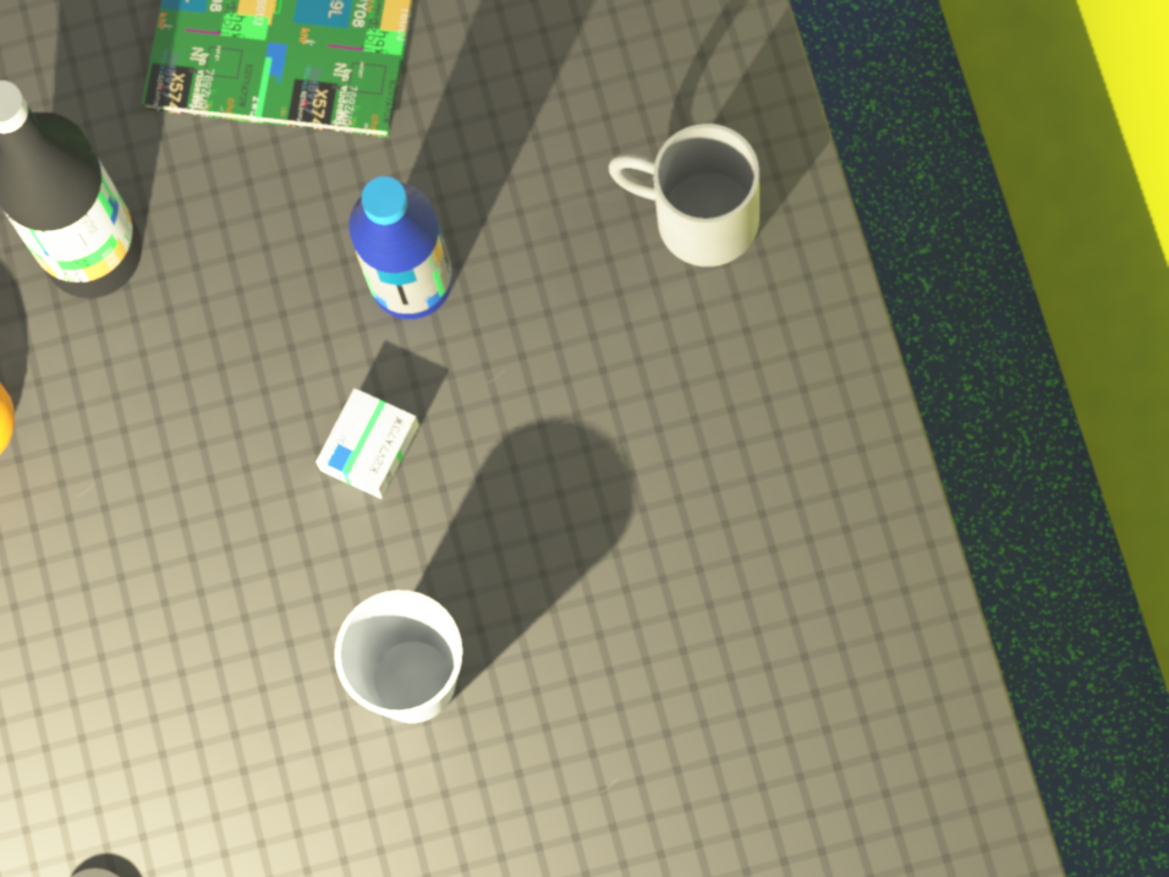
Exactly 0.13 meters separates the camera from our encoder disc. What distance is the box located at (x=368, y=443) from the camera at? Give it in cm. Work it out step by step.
Physical span ≈ 5.4 cm
Edge pixels: (335, 426), (401, 459)
Span in the image = √((401 - 335)² + (459 - 426)²) = 74 px
Focal length ≈ 3190 px
Distance = focal length · physical span / span in the image = 3190 · 5.4 / 74 = 232.8 cm
